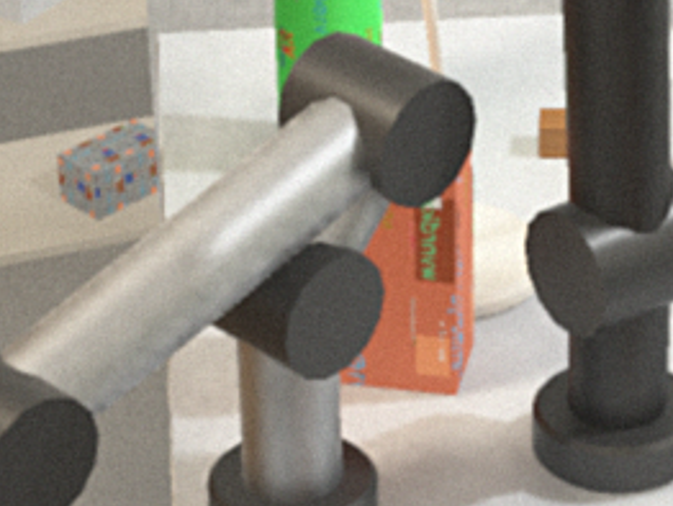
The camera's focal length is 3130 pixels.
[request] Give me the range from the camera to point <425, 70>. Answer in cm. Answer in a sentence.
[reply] Along the camera's viewing axis, point <425, 70> is 178 centimeters out.
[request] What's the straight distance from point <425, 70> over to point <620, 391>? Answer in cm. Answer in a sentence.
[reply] The segment joining point <425, 70> and point <620, 391> has a length of 25 centimeters.
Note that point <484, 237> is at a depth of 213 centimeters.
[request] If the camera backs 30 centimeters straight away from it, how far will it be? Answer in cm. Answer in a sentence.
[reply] Going by the figure you gave, it's 243 centimeters.
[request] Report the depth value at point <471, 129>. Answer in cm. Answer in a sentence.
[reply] Point <471, 129> has a depth from the camera of 180 centimeters.
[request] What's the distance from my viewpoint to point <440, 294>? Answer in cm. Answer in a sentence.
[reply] The camera sees point <440, 294> at a depth of 196 centimeters.
